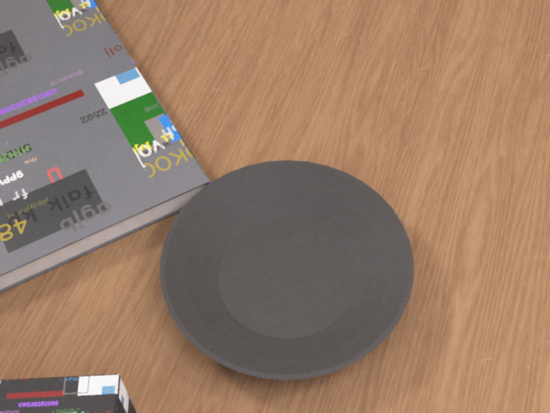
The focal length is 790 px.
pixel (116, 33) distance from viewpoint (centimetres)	60.6
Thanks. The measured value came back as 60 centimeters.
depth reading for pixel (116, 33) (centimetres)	60
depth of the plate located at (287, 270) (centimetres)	47.4
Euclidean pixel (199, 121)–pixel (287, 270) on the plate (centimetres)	13.5
